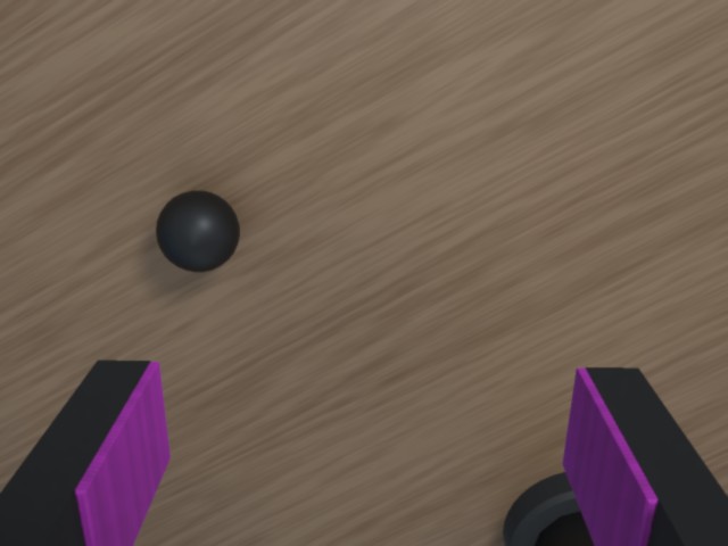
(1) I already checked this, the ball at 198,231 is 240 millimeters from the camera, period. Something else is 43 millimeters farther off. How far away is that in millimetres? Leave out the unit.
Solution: 283
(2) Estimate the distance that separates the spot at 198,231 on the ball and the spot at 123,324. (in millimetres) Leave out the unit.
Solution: 71
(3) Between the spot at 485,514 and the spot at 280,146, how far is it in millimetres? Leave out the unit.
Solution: 200
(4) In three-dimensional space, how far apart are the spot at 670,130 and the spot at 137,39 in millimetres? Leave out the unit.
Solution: 198
